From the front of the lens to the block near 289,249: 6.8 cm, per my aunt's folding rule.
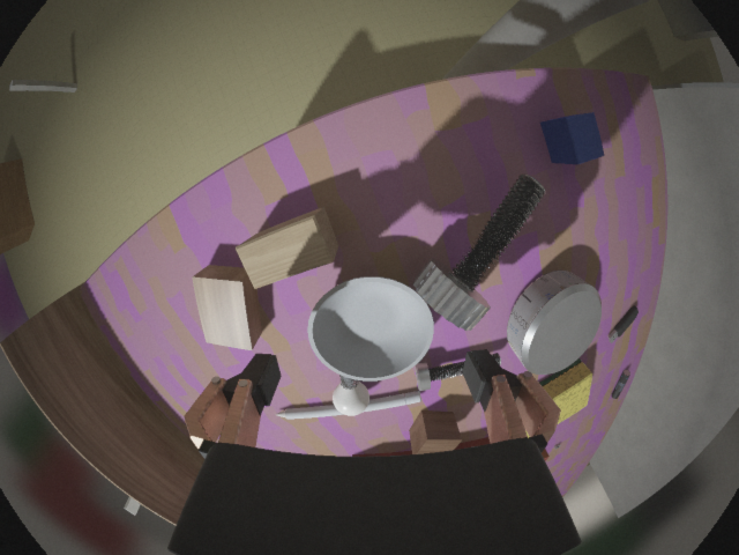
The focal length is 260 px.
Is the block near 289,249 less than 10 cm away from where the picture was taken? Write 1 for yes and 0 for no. 1
